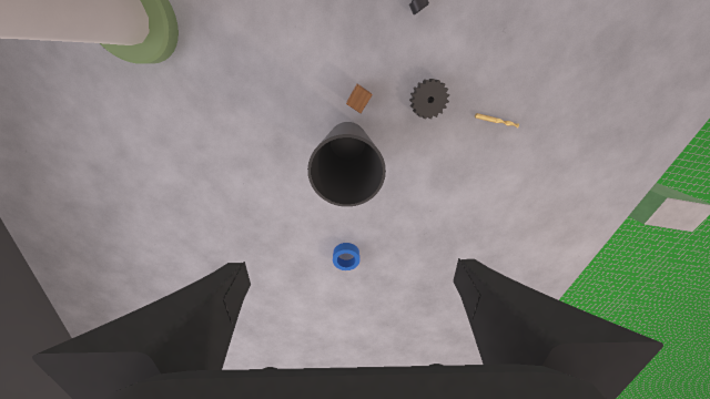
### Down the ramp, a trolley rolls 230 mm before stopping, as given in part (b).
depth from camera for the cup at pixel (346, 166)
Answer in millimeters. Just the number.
334

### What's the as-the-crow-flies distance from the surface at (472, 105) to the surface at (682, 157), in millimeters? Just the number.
1915

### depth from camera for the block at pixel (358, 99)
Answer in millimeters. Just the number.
294

